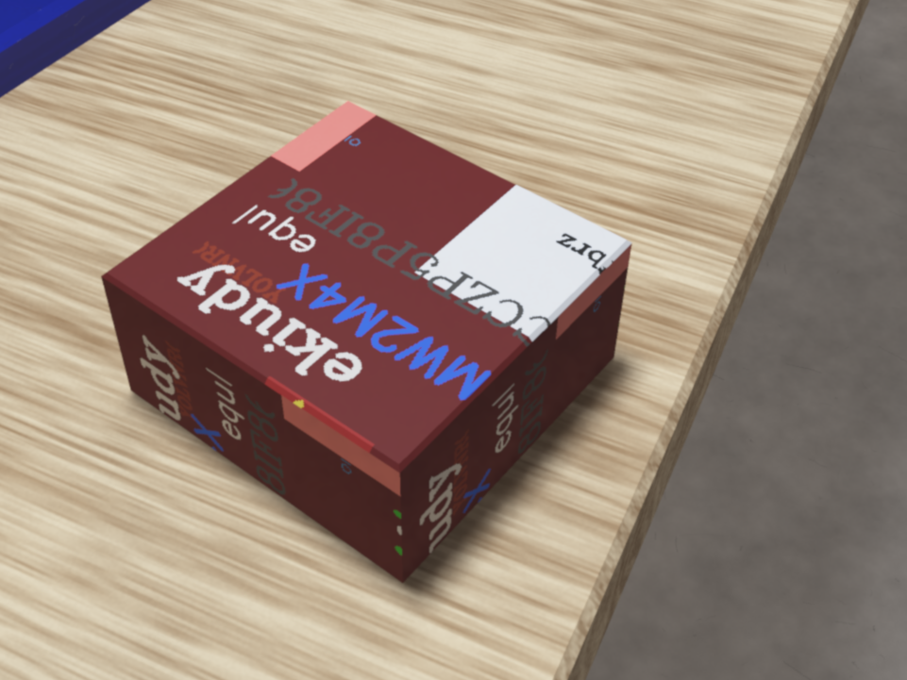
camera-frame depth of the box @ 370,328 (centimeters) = 21
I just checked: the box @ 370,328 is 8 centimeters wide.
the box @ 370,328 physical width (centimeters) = 8
